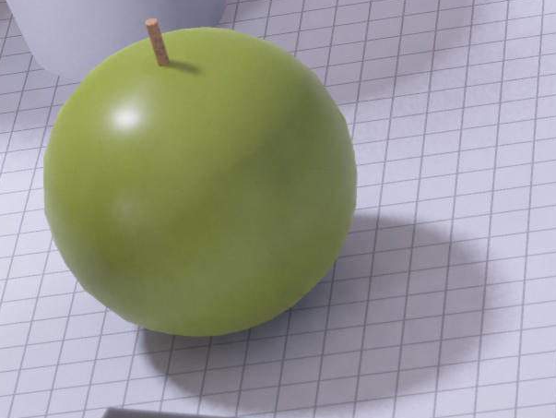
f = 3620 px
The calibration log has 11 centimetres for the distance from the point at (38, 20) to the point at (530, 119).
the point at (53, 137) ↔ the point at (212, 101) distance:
3 centimetres
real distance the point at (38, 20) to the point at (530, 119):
11 centimetres
